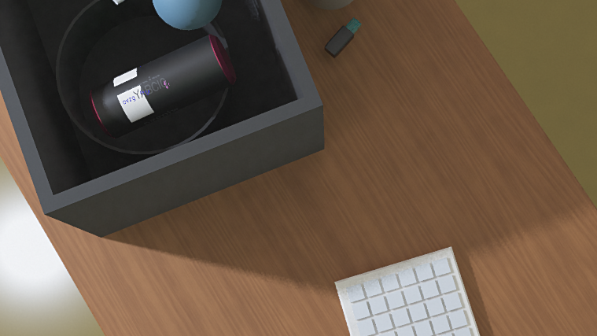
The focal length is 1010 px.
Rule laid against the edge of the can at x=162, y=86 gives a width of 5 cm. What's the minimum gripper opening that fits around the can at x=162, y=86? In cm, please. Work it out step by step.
Physical span ≈ 5.0 cm (given)
So the width is 5.0 cm.
